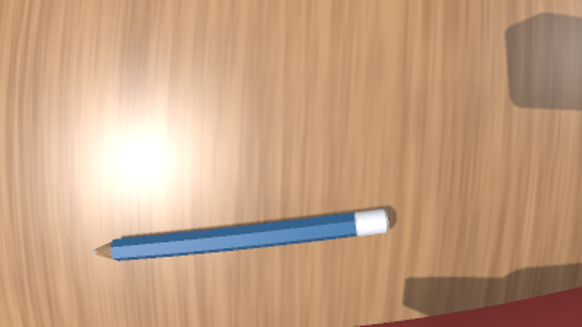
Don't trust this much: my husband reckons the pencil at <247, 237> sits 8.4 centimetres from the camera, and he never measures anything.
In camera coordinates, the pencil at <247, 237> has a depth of 16.1 centimetres.
